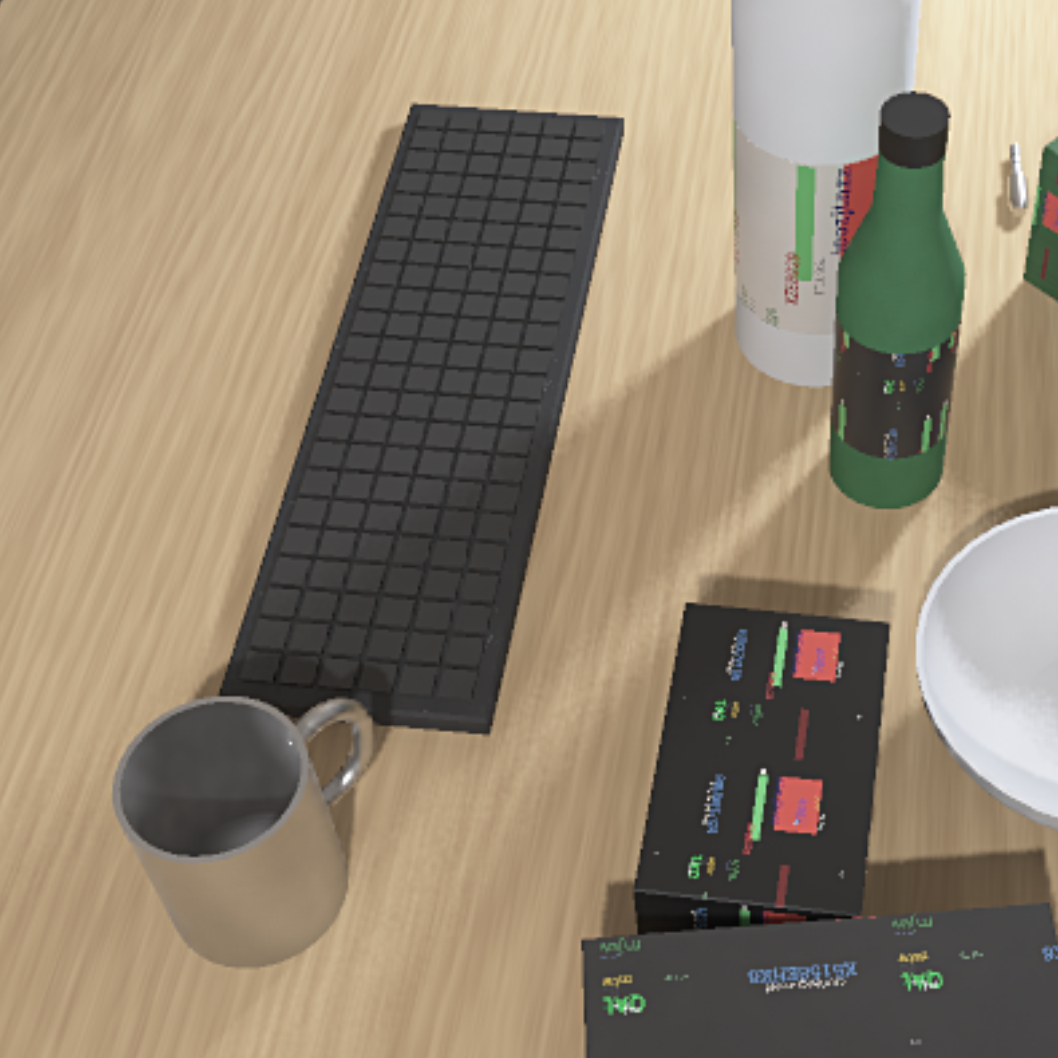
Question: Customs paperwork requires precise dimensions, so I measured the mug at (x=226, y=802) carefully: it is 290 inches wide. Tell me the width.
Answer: I think there's been a mix-up: it looks like 4 inches, not 290 inches.

